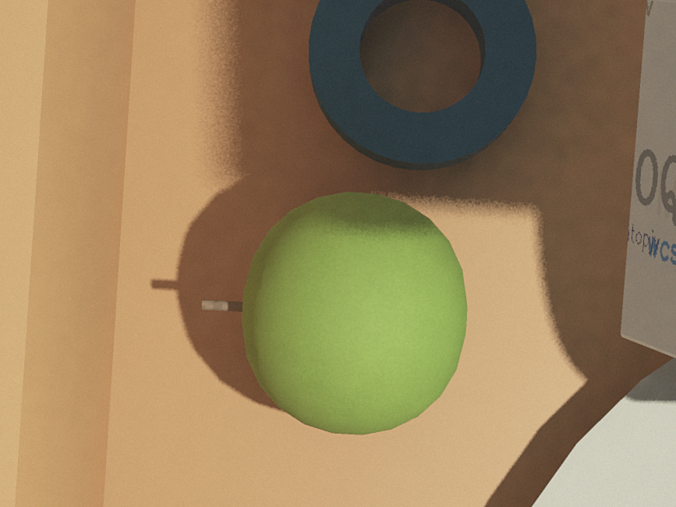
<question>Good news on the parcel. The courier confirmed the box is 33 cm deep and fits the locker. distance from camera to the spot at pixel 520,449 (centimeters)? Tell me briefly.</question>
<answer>Its depth is about 58.7 cm.</answer>
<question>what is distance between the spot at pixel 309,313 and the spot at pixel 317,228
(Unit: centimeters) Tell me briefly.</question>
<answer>That's roughly 2.2 cm.</answer>
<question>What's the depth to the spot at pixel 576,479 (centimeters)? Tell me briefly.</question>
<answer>It's roughly 56.6 cm from the lens.</answer>
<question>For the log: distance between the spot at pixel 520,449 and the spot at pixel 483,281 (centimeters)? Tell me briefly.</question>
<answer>4.5 cm or so.</answer>
